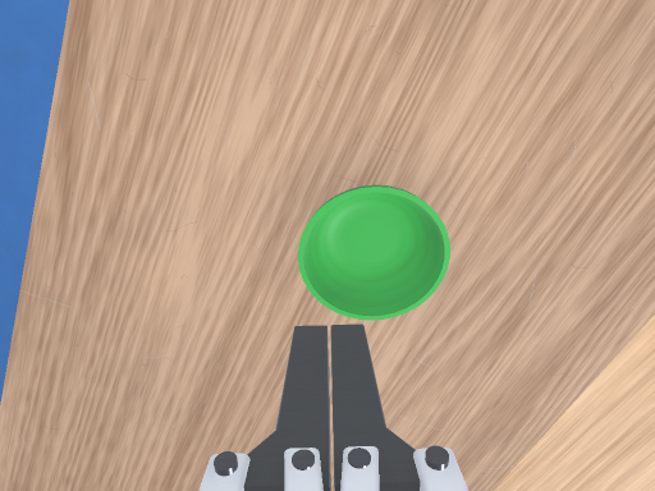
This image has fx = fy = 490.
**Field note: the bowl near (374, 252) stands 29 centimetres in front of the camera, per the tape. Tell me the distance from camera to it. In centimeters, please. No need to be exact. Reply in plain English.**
The camera sees the bowl near (374, 252) at a depth of 29 centimetres.

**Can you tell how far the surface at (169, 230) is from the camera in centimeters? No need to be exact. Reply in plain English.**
Seen from the camera, the surface at (169, 230) lies at a depth of 29 centimetres.

